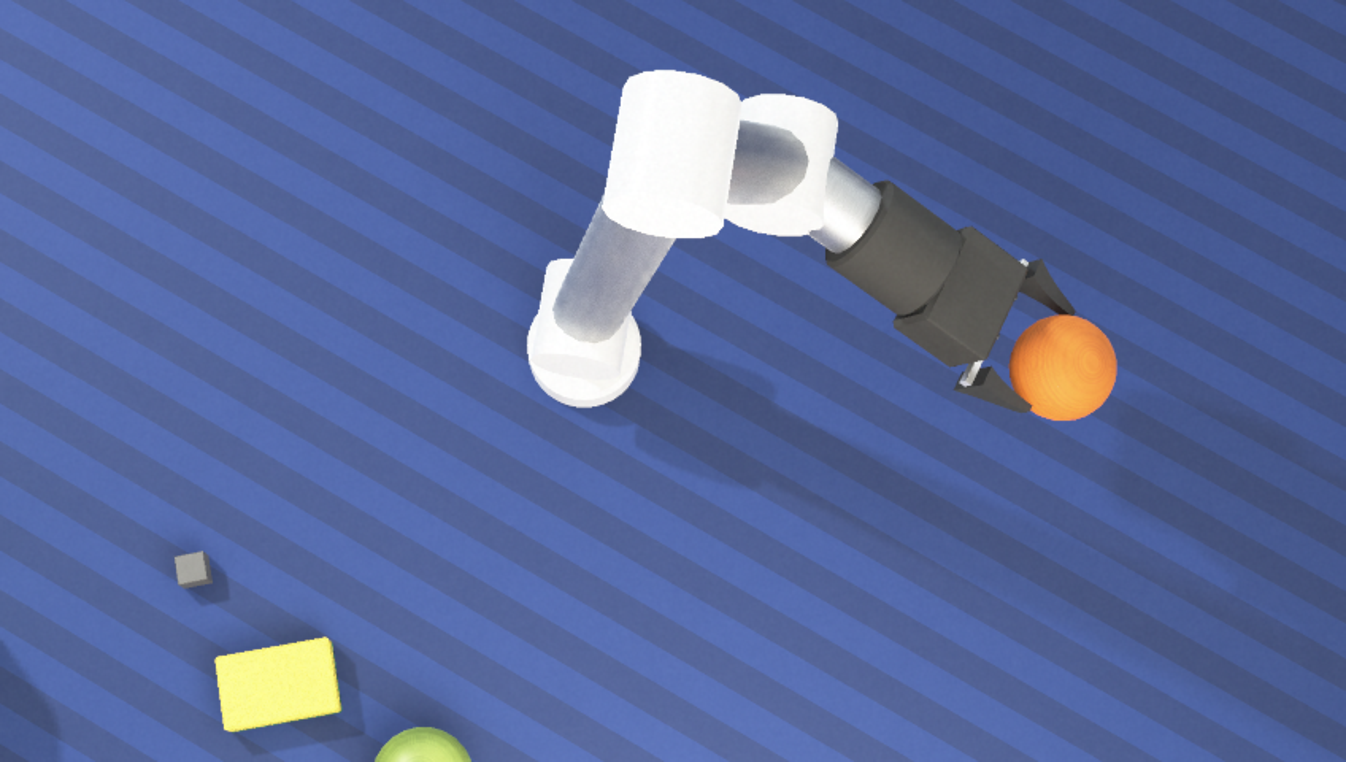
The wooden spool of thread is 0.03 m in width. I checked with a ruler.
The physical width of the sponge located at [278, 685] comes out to 0.06 m.
